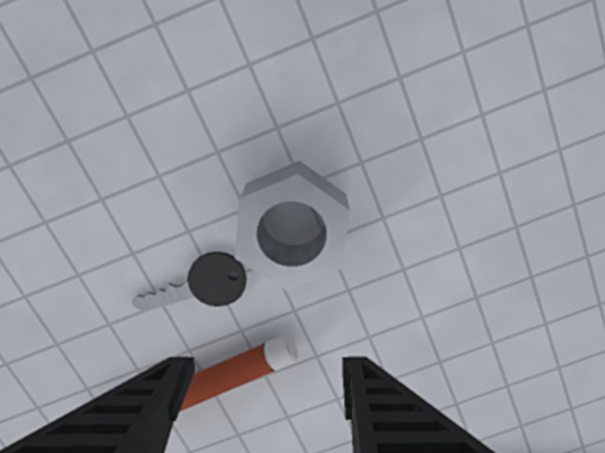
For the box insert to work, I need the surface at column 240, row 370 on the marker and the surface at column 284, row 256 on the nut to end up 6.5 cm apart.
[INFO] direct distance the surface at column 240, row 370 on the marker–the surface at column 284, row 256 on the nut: 5.4 cm
